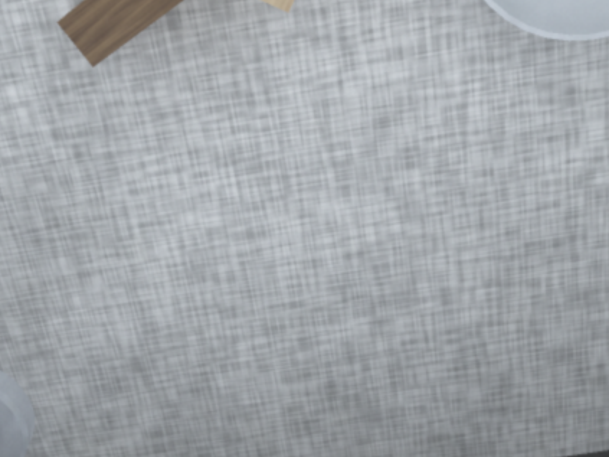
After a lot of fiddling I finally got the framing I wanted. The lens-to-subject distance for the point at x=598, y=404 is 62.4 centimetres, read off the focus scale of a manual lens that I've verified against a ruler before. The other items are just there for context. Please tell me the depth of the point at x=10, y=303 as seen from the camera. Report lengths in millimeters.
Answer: 561 mm.
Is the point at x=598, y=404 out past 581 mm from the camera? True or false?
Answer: True.
